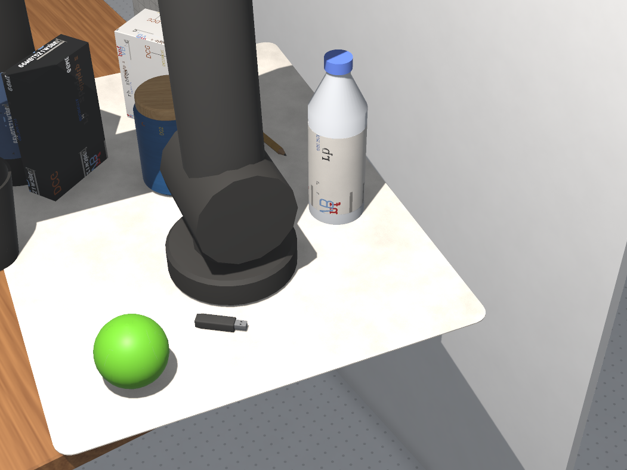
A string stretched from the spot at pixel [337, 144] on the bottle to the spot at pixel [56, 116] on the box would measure 0.322 metres.
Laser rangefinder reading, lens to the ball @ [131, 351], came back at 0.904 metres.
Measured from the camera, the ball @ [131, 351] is 0.904 metres away.
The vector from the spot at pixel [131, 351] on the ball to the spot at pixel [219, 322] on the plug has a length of 0.122 metres.
